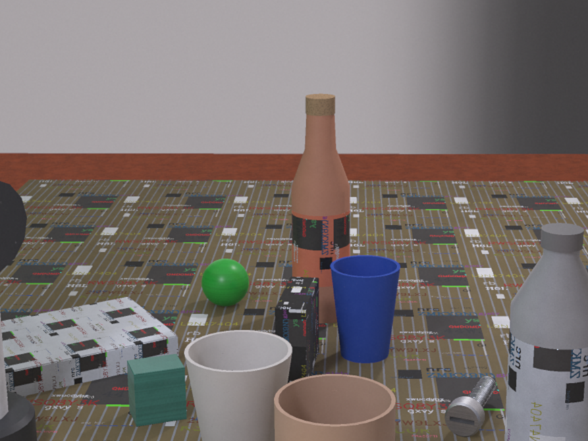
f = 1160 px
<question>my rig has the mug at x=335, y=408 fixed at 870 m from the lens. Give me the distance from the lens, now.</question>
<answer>I think there's been a mix-up: it looks like 871 mm, not 870 m.</answer>
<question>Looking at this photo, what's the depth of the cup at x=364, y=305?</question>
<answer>1068 mm</answer>
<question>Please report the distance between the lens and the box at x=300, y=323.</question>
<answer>1023 mm</answer>
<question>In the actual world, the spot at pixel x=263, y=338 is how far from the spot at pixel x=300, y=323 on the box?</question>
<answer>87 mm</answer>
